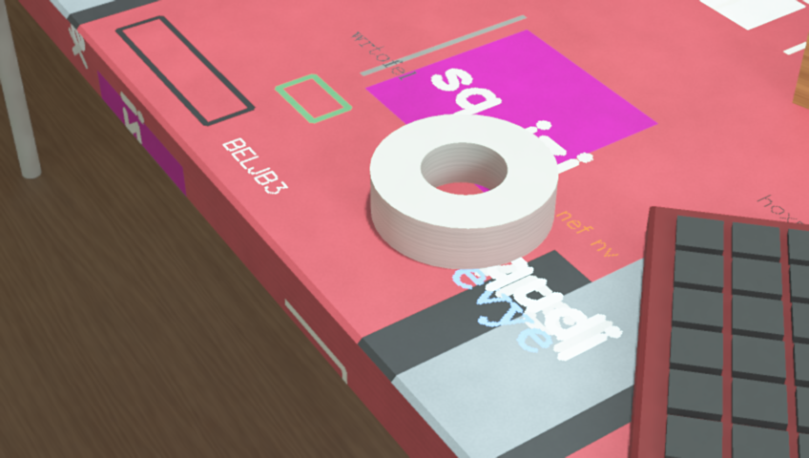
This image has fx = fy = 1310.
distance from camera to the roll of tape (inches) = 17.9
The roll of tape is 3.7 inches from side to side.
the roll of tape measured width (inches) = 3.7
